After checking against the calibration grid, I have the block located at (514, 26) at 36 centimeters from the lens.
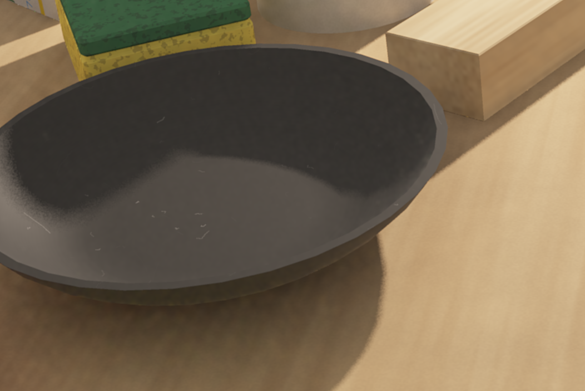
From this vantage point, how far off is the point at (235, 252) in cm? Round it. About 32 centimeters
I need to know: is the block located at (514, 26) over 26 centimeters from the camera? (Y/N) Y
